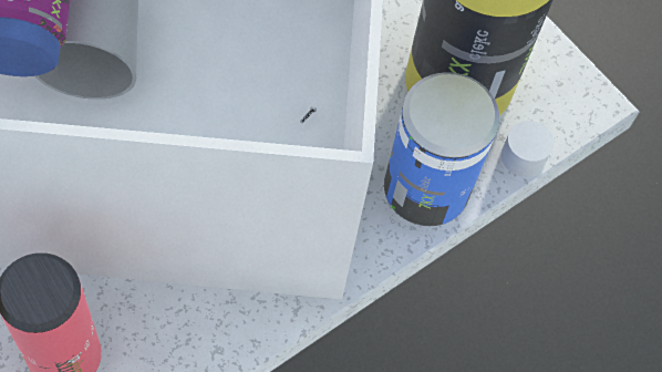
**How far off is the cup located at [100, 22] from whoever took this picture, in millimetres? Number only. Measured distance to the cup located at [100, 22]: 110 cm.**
1100

